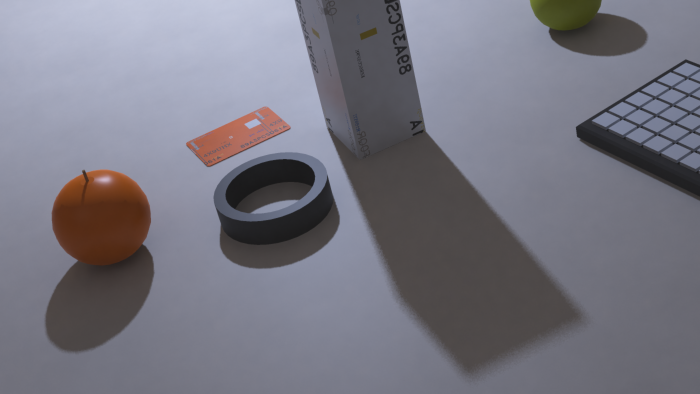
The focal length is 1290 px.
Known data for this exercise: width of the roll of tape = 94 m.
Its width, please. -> It looks closer to 94 millimeters, so I'd double-check that 94 m.
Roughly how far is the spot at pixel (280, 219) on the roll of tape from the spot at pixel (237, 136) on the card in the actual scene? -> 181 millimeters.
